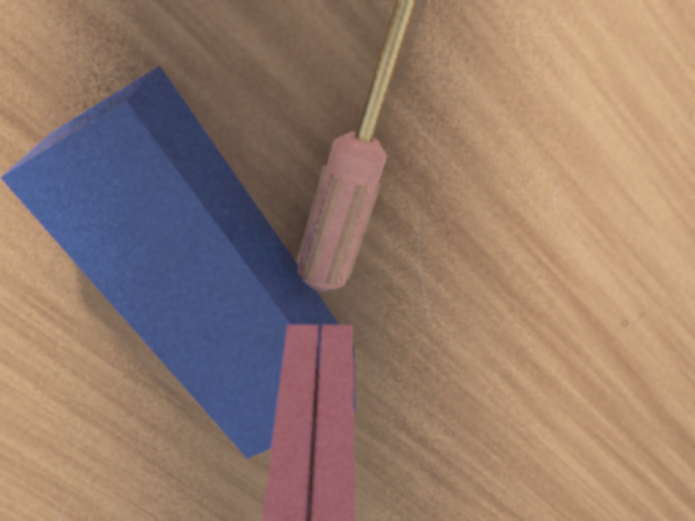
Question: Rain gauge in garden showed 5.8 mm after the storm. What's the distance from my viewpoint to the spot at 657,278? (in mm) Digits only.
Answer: 214

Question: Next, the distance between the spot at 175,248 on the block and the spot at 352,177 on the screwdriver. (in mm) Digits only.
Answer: 49

